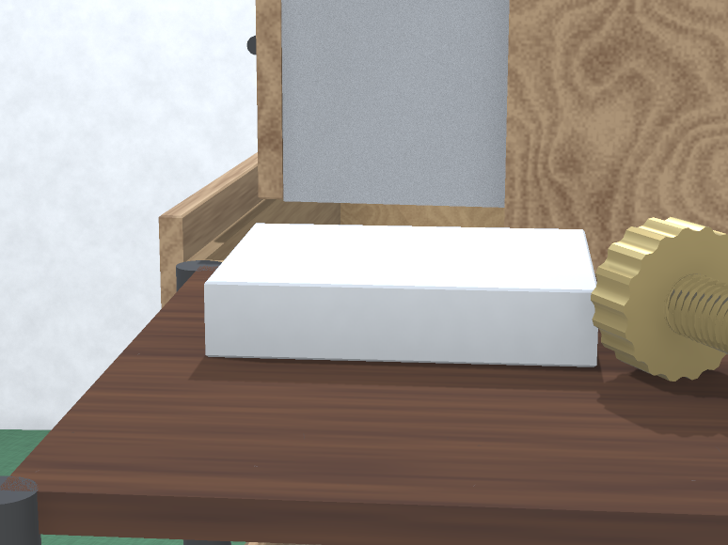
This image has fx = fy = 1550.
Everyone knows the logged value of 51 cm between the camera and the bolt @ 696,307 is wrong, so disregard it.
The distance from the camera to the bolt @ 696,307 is 45 cm.
